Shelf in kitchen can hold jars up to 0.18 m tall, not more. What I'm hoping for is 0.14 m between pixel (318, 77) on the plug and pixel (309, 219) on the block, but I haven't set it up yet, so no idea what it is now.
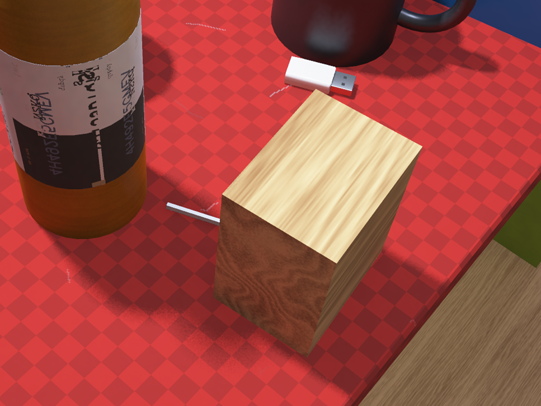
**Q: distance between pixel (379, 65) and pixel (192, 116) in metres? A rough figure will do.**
0.11 m

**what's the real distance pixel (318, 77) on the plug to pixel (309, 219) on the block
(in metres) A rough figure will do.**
0.16 m

